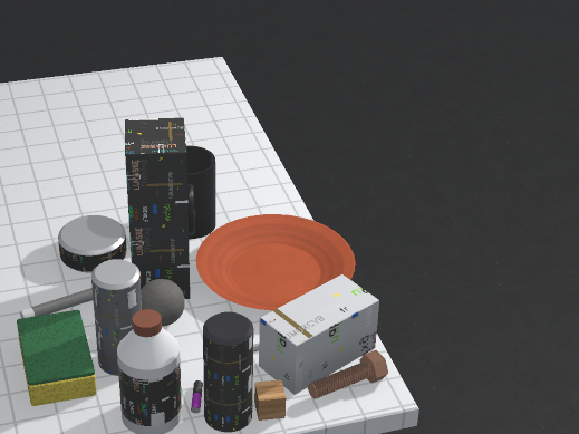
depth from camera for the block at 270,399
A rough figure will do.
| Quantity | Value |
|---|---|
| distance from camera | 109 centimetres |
109 centimetres
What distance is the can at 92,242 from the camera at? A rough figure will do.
approx. 126 centimetres
